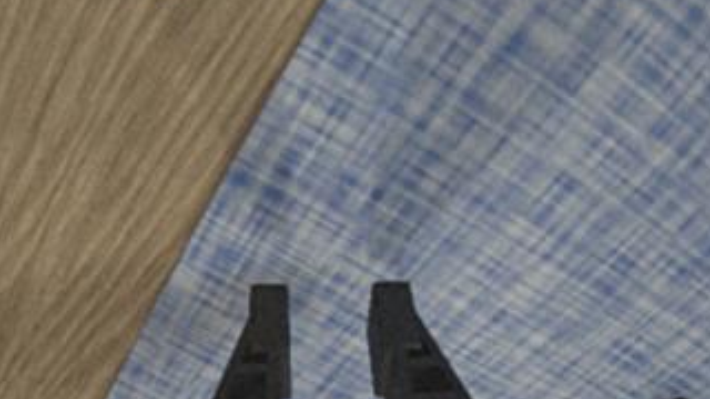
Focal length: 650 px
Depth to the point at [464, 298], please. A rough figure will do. approximately 0.16m
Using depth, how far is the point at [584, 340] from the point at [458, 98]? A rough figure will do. approximately 0.08m
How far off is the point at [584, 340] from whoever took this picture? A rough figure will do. approximately 0.17m
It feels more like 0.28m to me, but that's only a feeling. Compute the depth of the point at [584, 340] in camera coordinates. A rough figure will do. approximately 0.17m
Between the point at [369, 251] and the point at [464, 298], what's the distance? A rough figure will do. approximately 0.03m
